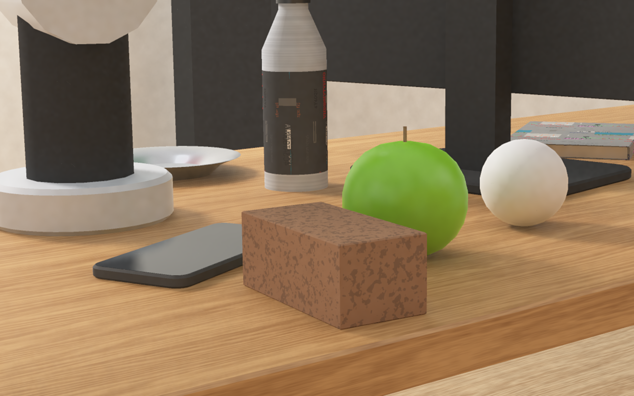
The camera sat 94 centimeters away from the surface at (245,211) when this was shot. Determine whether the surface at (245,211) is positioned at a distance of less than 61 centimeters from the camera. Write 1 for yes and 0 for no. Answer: 0
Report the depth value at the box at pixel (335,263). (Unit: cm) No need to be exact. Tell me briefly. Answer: The z-distance from the camera to the box at pixel (335,263) is 83 centimeters.
